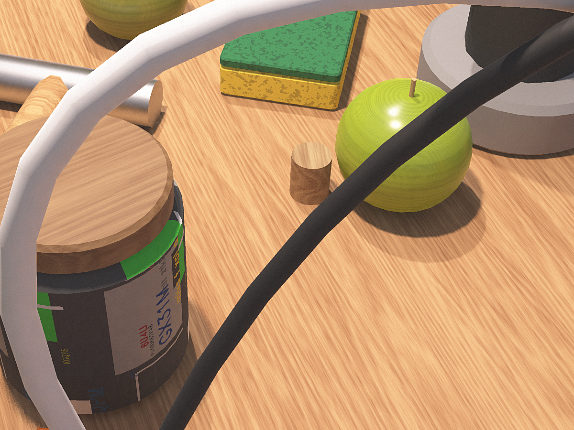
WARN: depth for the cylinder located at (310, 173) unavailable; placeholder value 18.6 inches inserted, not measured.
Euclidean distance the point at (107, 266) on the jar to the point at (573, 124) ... 11.4 inches
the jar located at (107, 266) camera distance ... 14.4 inches
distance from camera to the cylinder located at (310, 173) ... 19.8 inches
